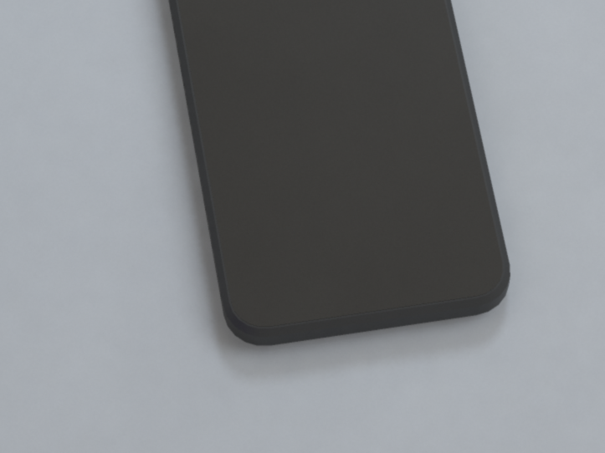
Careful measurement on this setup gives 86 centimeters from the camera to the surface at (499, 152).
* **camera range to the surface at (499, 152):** 86 centimeters.
